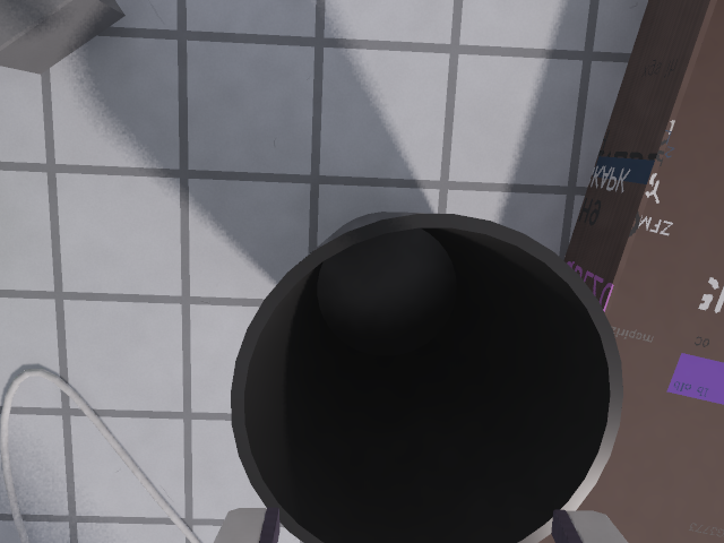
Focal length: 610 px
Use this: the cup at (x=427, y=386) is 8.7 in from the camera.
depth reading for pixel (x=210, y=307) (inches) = 9.6
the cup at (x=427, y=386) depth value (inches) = 8.7
